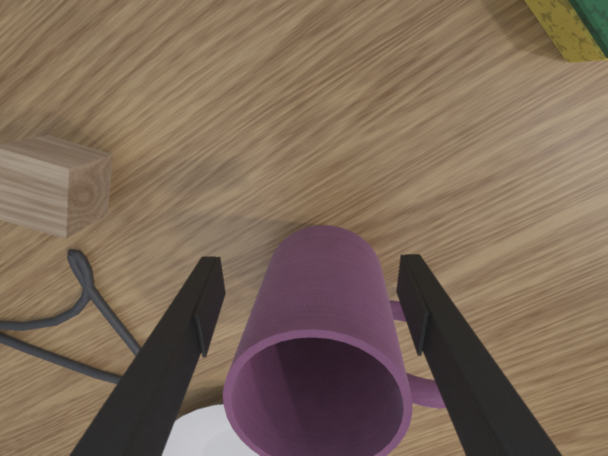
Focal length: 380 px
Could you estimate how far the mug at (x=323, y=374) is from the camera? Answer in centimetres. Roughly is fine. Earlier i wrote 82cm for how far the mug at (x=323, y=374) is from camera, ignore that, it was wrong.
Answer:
19
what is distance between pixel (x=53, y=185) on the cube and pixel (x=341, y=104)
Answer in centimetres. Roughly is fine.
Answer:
14
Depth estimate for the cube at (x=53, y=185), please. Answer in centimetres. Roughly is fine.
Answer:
17
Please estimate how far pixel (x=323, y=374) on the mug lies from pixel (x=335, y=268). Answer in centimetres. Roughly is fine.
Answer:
6
